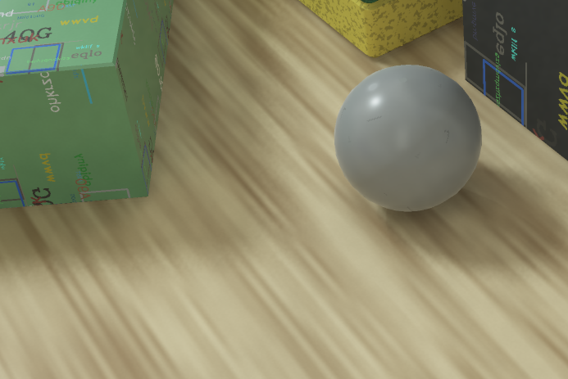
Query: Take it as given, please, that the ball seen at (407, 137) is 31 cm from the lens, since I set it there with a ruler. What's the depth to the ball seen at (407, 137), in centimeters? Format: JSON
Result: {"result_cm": 31}
